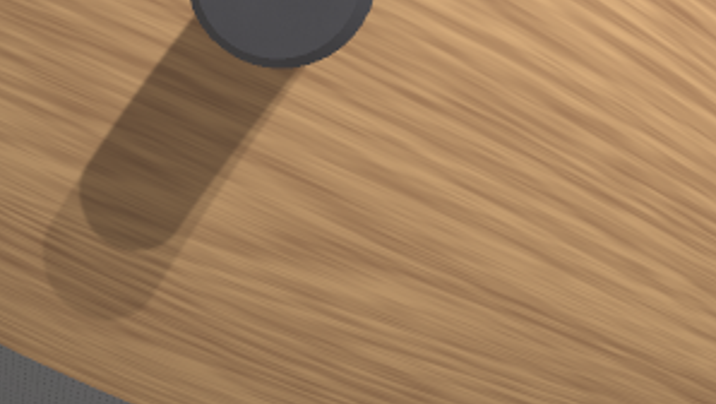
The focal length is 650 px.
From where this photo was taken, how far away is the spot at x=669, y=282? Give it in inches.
14.1

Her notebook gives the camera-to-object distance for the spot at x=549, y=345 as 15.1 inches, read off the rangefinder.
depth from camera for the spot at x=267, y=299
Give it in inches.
15

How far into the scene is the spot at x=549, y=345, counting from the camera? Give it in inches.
15.1

